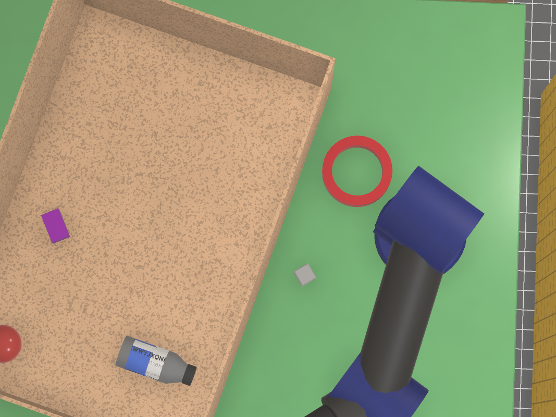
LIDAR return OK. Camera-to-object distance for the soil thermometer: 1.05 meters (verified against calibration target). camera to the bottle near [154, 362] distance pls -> 2.79 meters
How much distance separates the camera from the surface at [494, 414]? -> 2.83 meters
